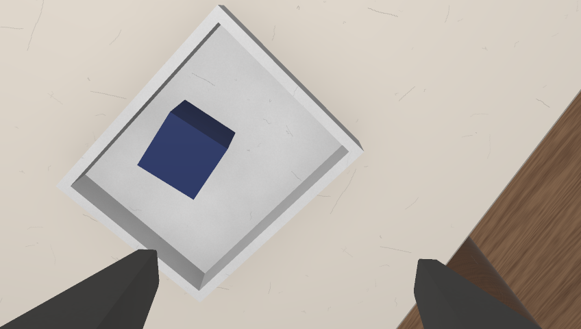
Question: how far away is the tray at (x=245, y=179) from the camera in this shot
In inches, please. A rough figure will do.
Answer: About 10 in

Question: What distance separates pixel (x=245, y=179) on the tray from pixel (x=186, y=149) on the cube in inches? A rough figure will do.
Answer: About 2 in

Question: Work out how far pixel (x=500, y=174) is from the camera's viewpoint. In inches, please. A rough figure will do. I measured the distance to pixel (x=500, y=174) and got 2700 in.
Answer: 2700 in can't be right. It looks like about 10 in.

